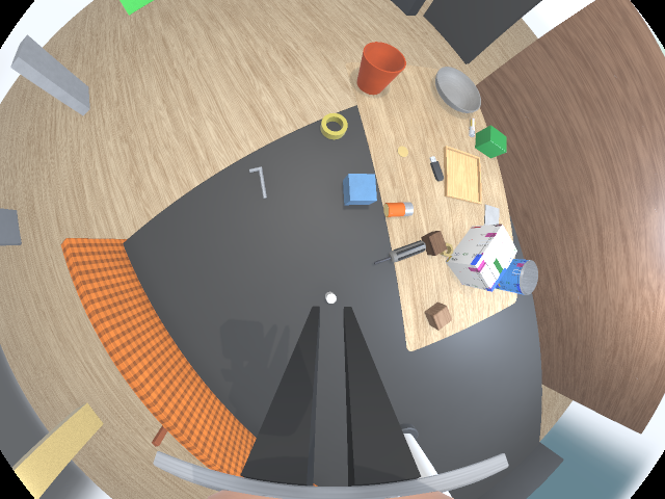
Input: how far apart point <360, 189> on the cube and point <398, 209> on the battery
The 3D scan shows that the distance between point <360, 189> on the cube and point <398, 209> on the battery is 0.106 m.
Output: The distance from point <360, 189> on the cube to point <398, 209> on the battery is 0.106 m.
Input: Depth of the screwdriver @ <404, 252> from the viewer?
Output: The distance between the lens and the screwdriver @ <404, 252> is 0.539 m.
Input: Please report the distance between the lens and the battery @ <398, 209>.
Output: The battery @ <398, 209> sits 0.529 m from the camera.
